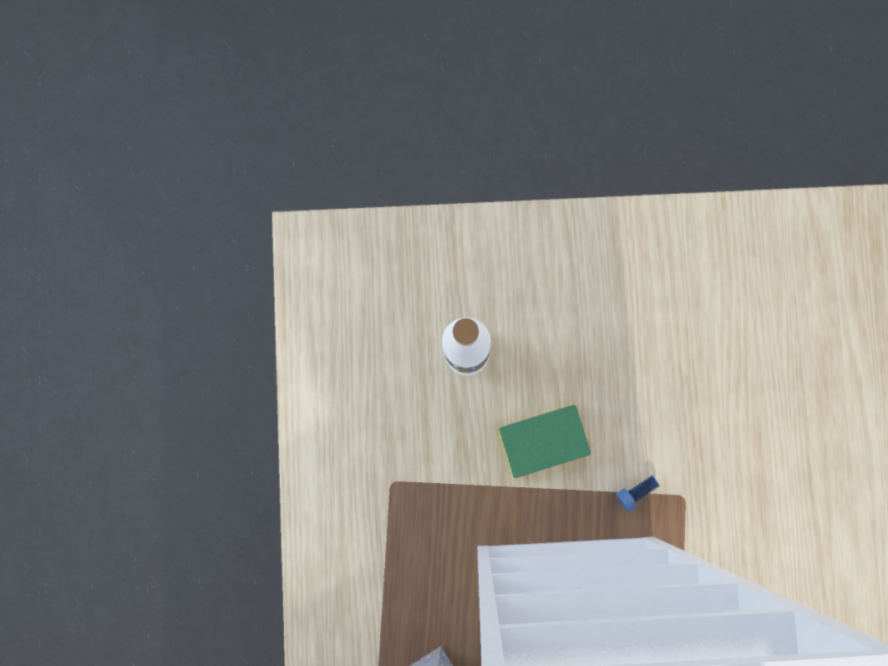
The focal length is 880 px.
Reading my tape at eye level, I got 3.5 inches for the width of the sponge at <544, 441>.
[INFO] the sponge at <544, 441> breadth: 3.5 inches
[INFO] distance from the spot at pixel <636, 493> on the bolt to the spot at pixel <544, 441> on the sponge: 7.1 inches
